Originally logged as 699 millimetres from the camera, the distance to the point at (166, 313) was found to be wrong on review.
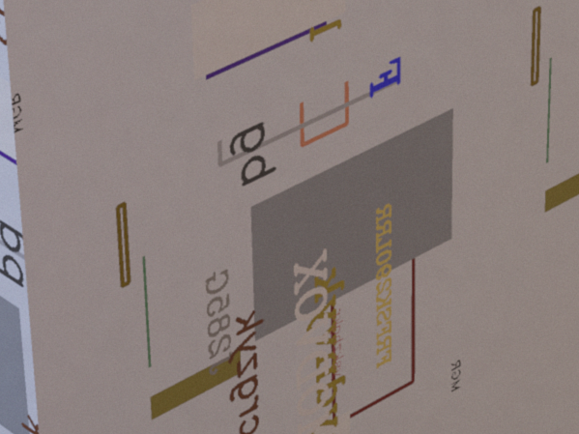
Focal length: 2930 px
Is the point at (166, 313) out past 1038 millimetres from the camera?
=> no
